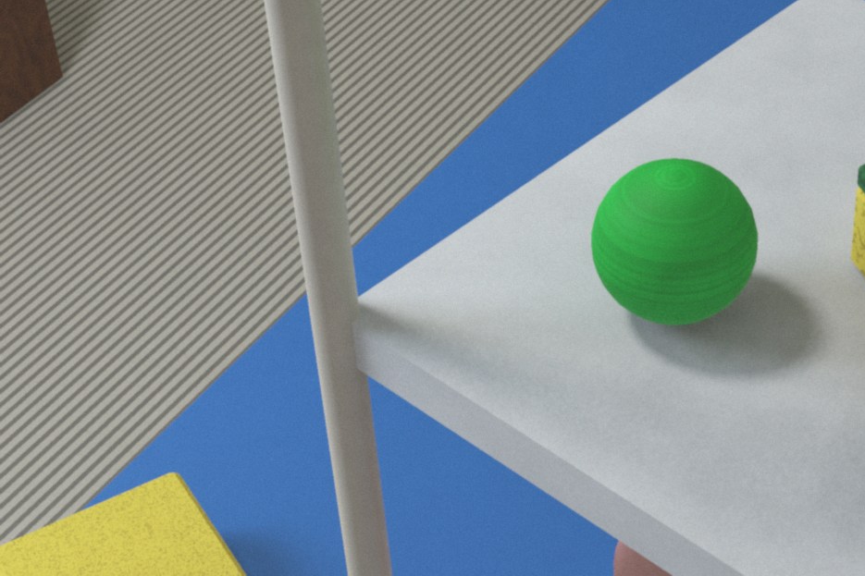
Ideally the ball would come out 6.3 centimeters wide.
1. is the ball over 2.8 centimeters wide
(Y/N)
Y
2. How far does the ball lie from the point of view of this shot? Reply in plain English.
Roughly 48 centimeters.
